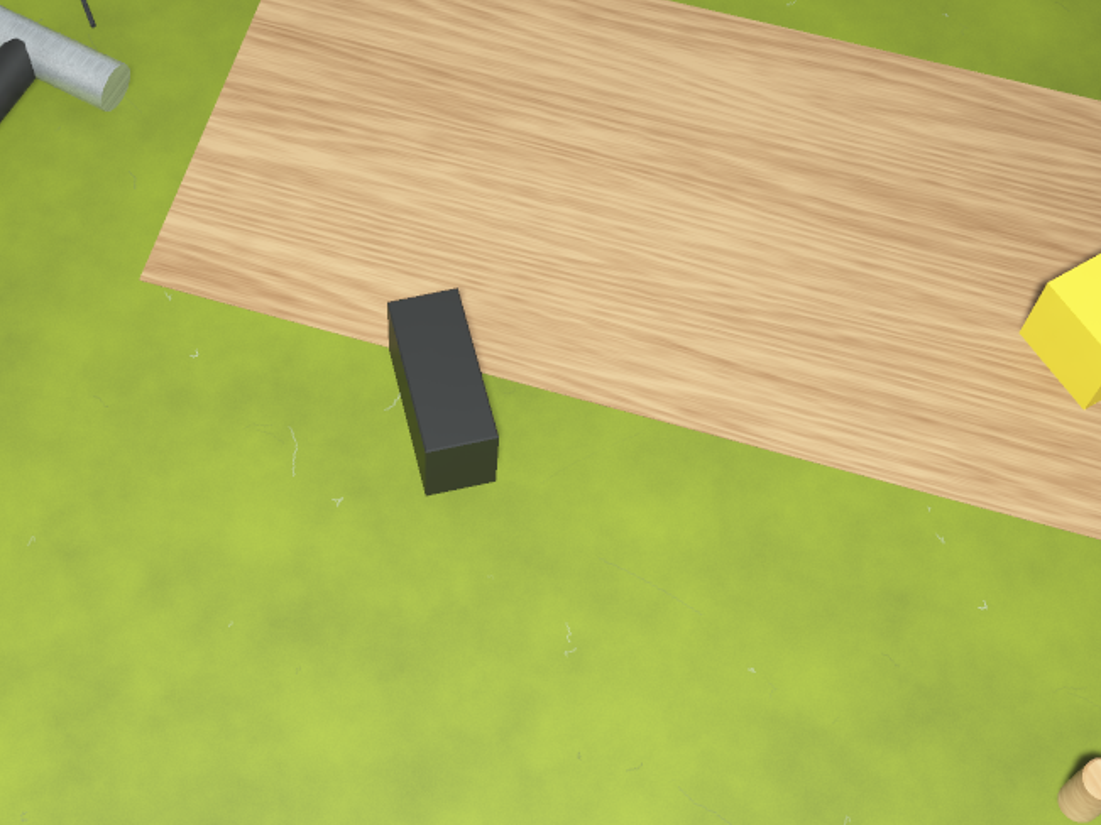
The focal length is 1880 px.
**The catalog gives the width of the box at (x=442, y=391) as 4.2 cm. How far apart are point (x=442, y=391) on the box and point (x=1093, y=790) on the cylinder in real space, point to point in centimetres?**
36.6

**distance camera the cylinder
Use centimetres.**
88

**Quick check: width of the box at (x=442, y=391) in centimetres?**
4.2

